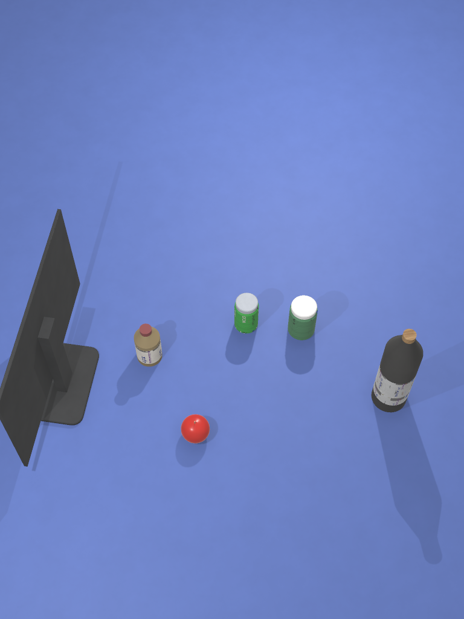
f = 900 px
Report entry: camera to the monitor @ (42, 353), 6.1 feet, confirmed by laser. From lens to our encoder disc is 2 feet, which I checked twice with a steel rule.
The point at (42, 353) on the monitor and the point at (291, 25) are 4.4 feet apart.
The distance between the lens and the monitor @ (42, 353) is 6.1 feet.
